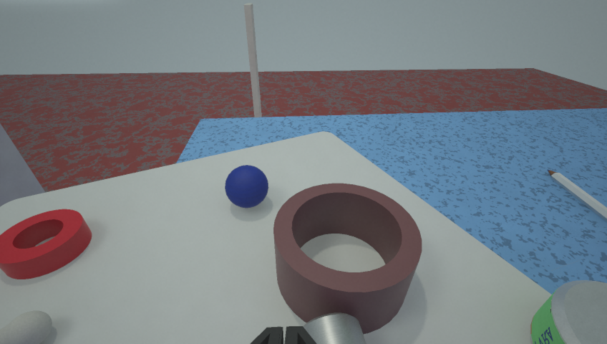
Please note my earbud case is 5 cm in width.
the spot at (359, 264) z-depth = 22.1 cm
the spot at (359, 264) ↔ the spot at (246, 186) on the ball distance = 12 cm
